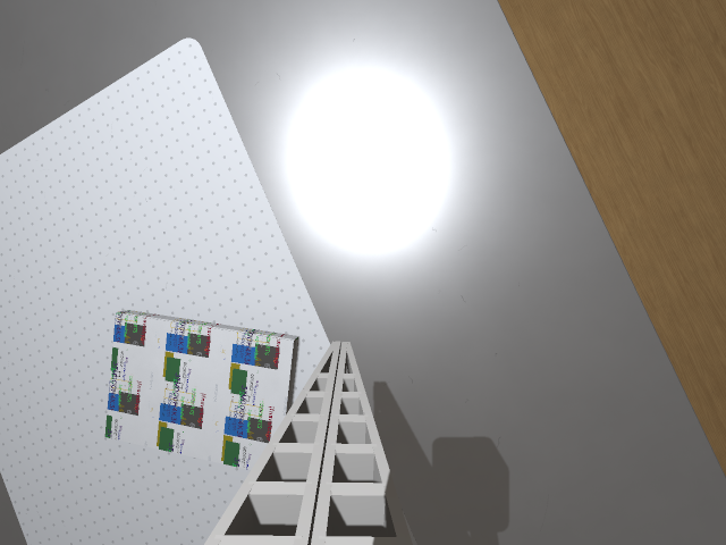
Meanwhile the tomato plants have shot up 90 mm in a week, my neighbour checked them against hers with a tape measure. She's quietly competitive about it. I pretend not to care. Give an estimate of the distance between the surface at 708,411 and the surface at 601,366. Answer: ~1049 mm.
